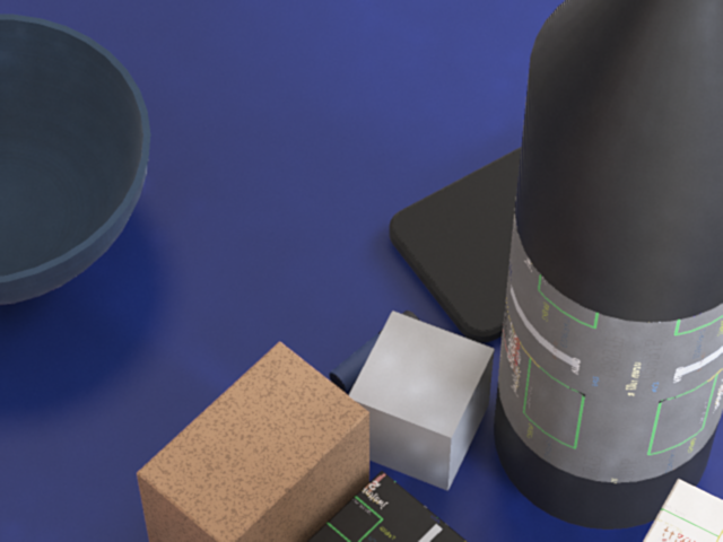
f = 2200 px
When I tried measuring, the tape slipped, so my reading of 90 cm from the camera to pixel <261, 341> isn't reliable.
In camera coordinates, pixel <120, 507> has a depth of 87.4 cm.
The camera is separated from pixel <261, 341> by 91.6 cm.
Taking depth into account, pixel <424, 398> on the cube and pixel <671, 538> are 21.3 cm apart.
